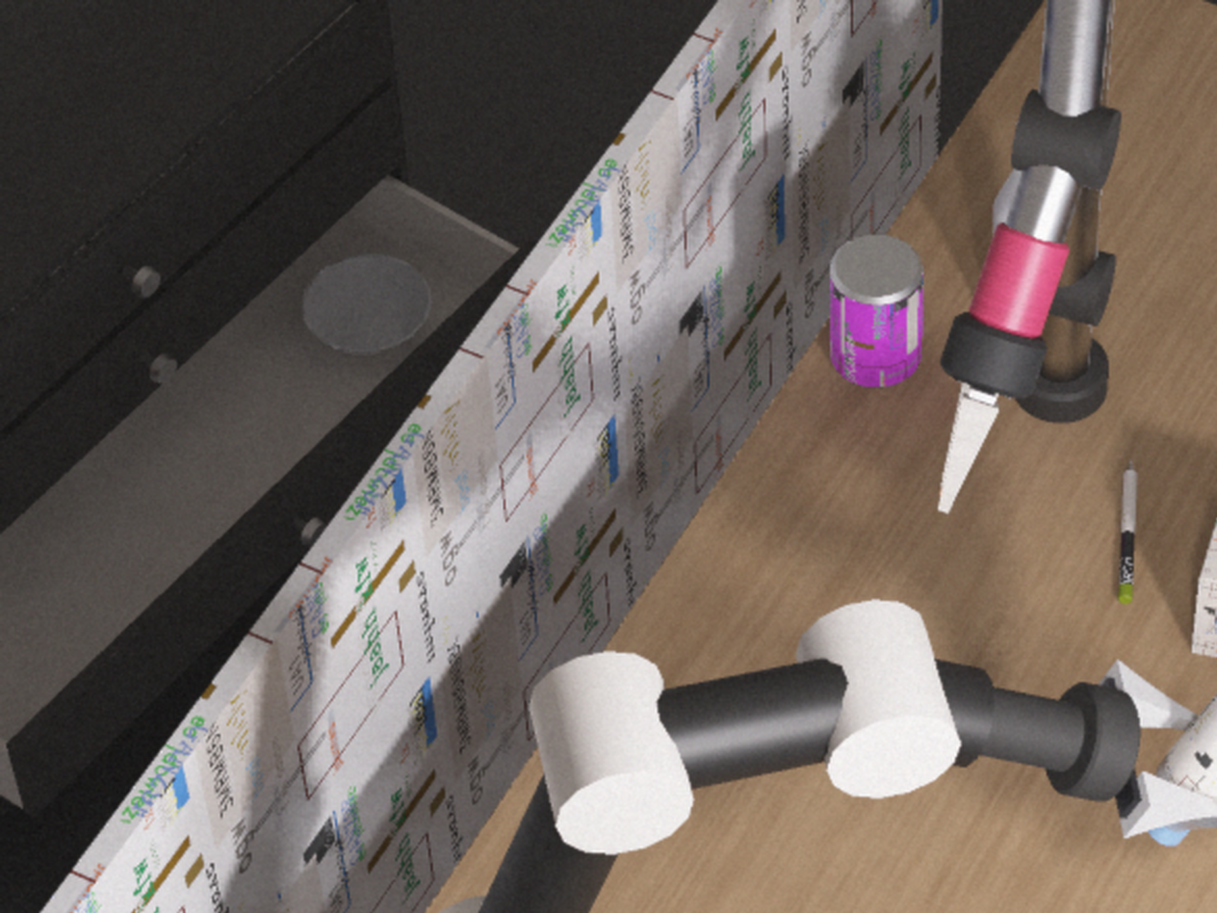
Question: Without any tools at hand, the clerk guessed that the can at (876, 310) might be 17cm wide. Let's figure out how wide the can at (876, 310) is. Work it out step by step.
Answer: Depth ≈ 340.0 cm
Opposite edges: (831, 311), (920, 311)
Size in the image = 920 - 831 = 89 px
Focal length ≈ 4300 px
Physical size = depth * size in the image / focal length = 340.0 * 89 / 4300 = 7.0 cm
